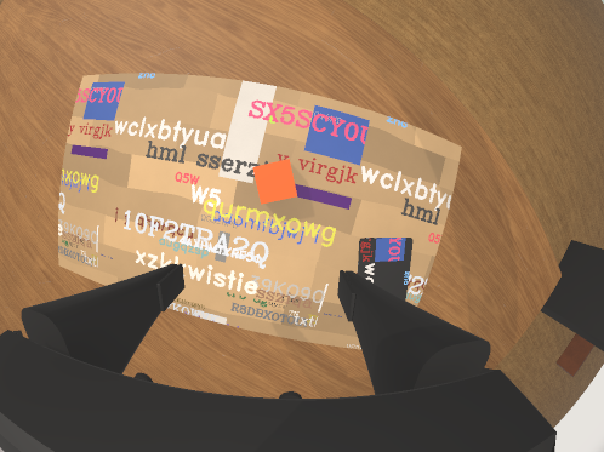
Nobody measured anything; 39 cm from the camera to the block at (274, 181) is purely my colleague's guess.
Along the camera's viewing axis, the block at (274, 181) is 20 cm out.
